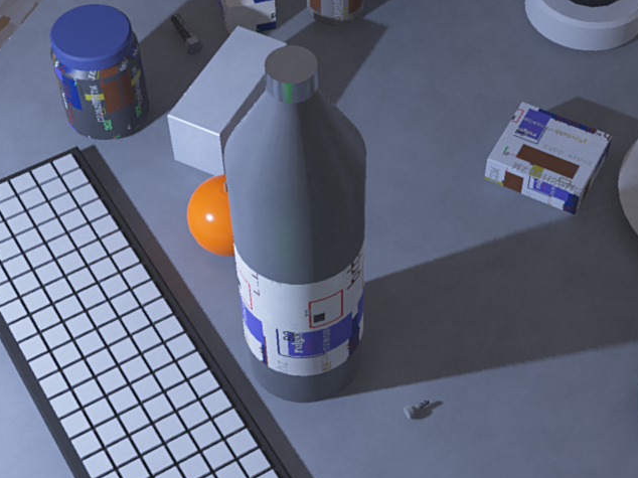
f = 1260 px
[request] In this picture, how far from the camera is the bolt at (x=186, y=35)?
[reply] Roughly 1.155 meters
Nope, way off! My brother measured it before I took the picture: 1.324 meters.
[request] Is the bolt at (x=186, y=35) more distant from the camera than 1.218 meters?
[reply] Yep
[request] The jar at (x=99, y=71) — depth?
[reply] Roughly 1.181 meters
